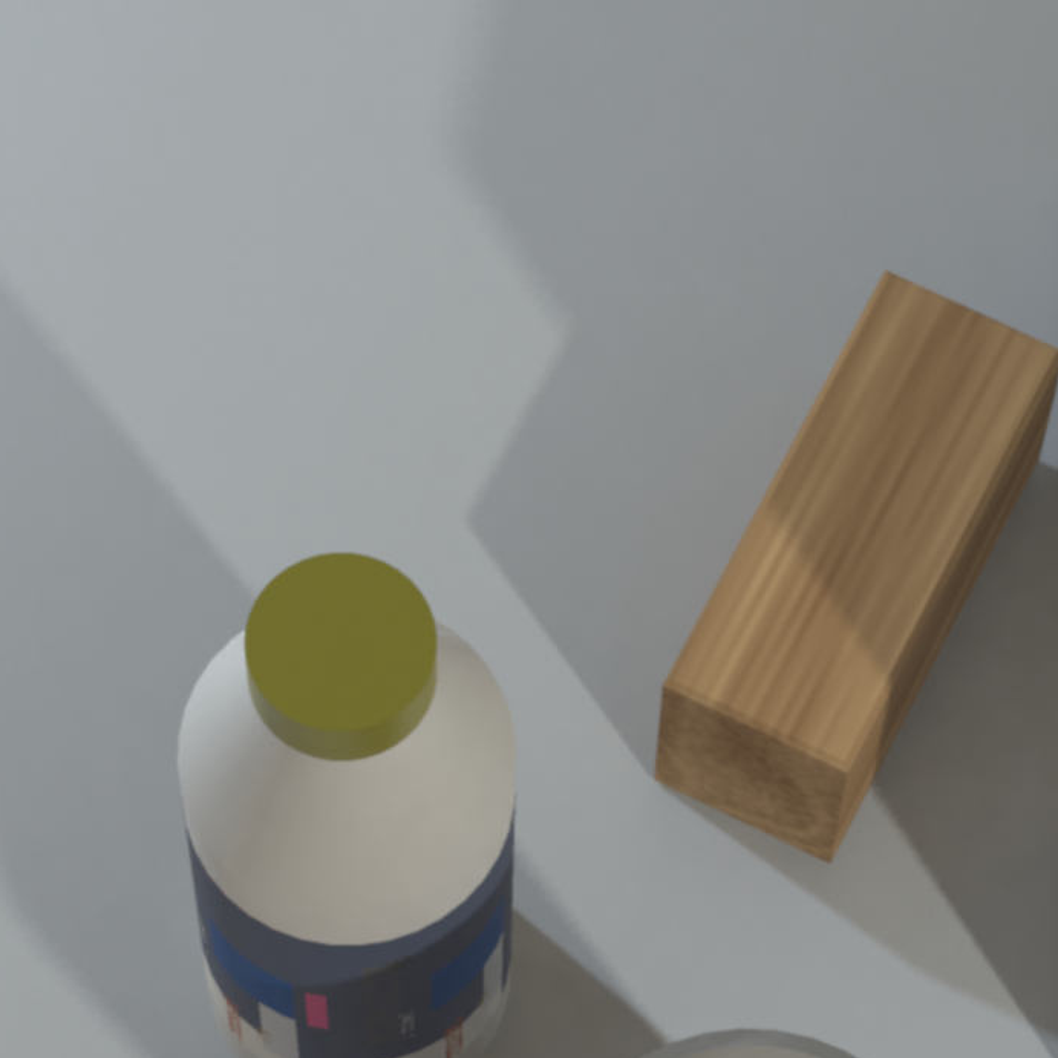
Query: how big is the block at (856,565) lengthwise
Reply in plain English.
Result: around 0.103 m
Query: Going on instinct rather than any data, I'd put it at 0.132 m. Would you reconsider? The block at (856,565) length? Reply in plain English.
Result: 0.103 m.
